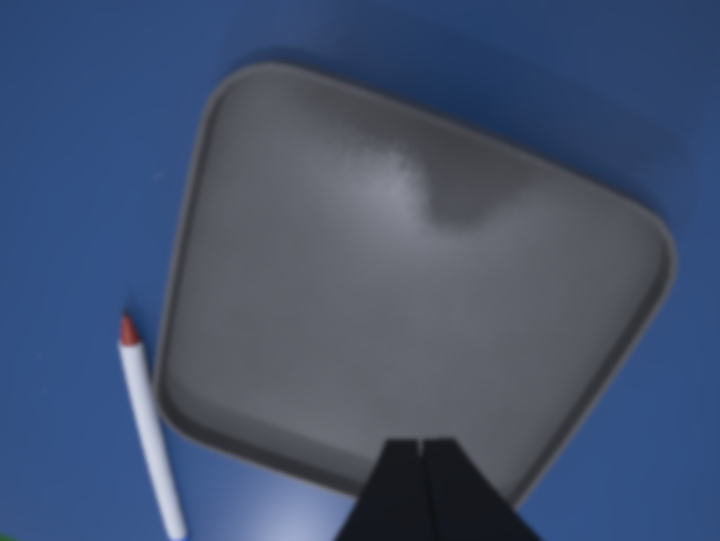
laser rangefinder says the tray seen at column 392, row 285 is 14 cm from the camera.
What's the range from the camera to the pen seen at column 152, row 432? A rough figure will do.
17 cm.
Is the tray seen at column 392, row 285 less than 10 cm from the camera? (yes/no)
No.
